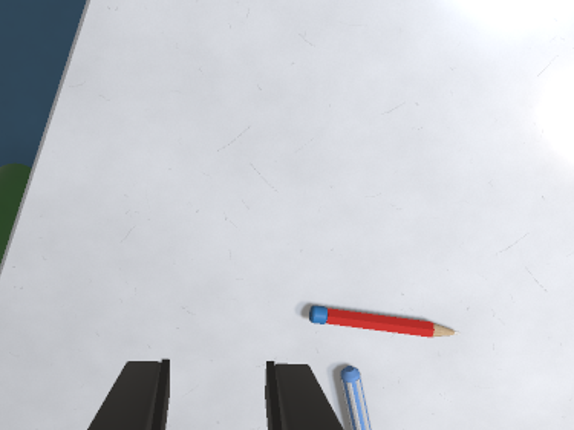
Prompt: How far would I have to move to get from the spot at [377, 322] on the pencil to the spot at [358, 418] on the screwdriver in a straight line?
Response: Roughly 63 mm.

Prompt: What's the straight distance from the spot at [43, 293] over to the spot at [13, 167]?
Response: Roughly 698 mm.

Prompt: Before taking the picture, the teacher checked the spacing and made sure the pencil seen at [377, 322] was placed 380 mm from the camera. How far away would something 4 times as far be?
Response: 1520 mm.

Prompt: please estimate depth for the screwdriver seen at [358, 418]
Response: Roughly 403 mm.

